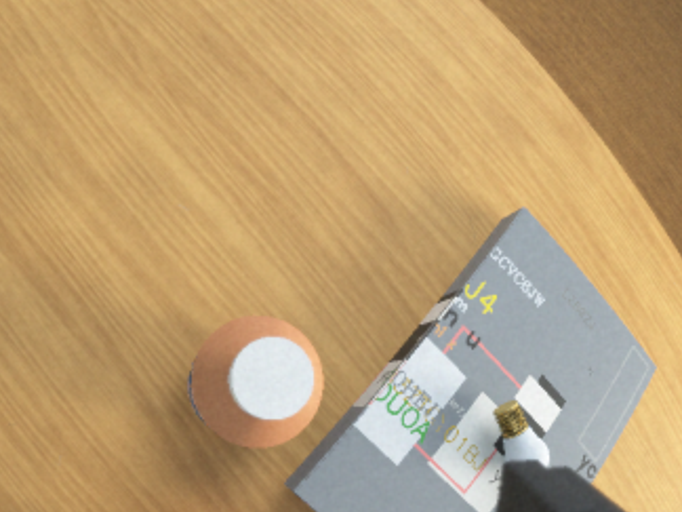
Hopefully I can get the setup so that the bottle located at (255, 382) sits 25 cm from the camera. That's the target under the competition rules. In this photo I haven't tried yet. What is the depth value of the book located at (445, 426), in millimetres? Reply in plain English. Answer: The distance from the camera to the book located at (445, 426) is 310 millimeters.
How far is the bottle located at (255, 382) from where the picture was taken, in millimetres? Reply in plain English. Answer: The distance between the lens and the bottle located at (255, 382) is 195 millimeters.
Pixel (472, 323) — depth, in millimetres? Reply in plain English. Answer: Pixel (472, 323) has a depth from the camera of 331 millimeters.
